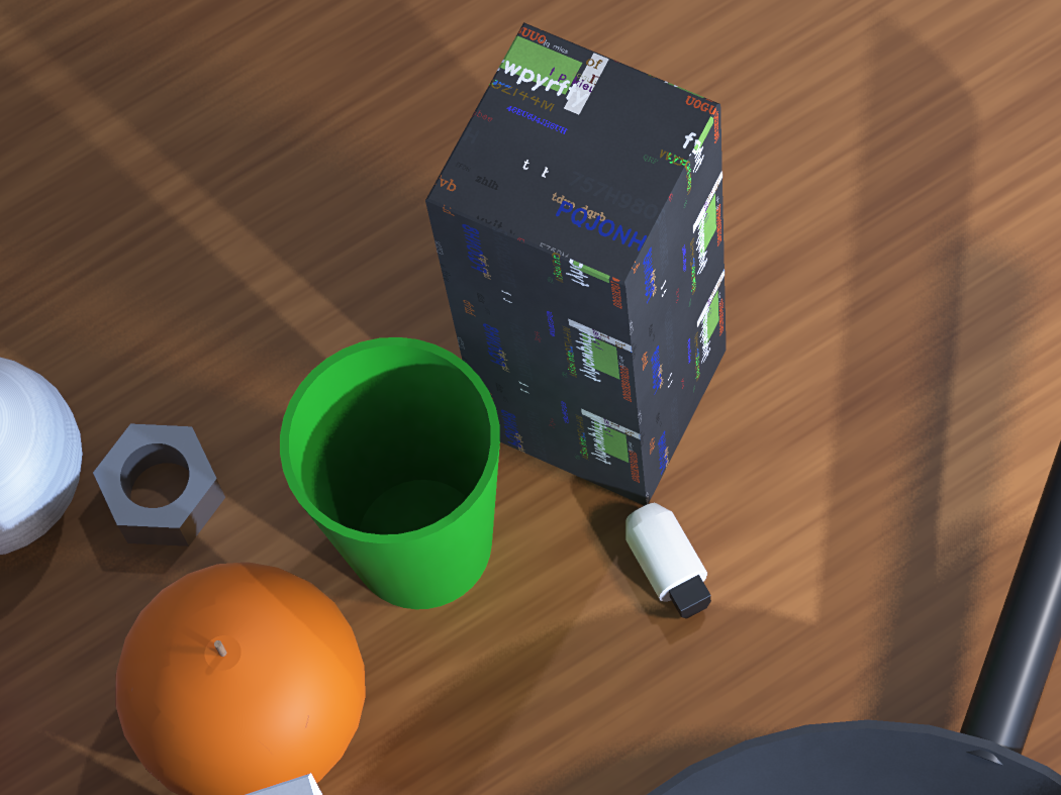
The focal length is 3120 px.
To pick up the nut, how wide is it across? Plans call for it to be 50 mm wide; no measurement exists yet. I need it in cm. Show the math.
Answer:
Distance from the camera ~ 111.1 cm
Edges: (109, 508), (209, 461)
Span in pixels = sqrt((209 - 109)**2 + (508 - 461)**2) = 110 px
True span = distance from the camera * span in pixels / focal length = 111.1 * 110 / 3120 = 3.9 cm
